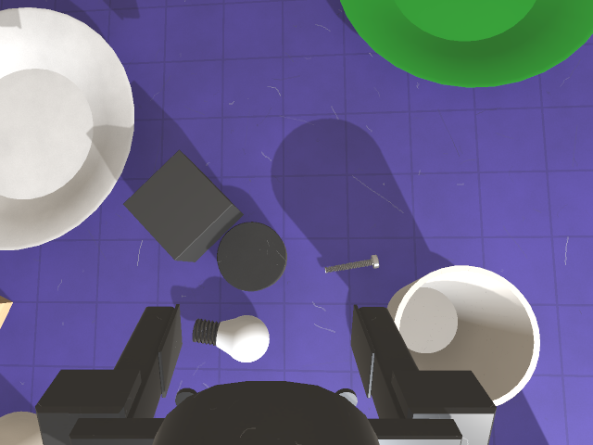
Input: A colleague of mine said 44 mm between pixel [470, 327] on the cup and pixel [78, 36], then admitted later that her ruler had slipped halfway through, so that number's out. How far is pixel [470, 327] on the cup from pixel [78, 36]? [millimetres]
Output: 353
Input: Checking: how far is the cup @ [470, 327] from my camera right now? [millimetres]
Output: 287
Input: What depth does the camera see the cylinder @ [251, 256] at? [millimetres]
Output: 291
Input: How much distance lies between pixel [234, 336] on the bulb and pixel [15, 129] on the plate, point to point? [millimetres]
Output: 241
